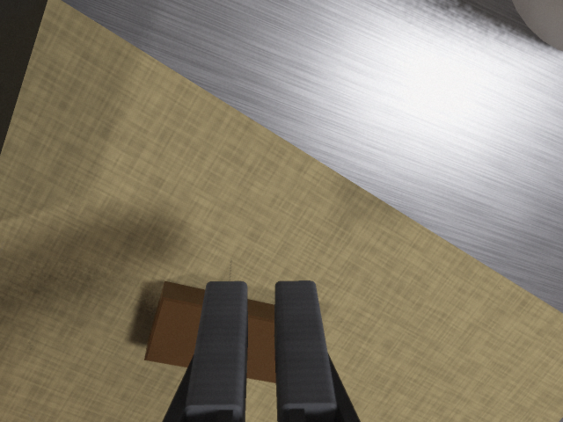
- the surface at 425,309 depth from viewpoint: 8 inches
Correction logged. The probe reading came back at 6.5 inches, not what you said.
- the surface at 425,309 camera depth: 6.5 inches
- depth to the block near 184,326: 5.5 inches
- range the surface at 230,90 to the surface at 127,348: 3.4 inches
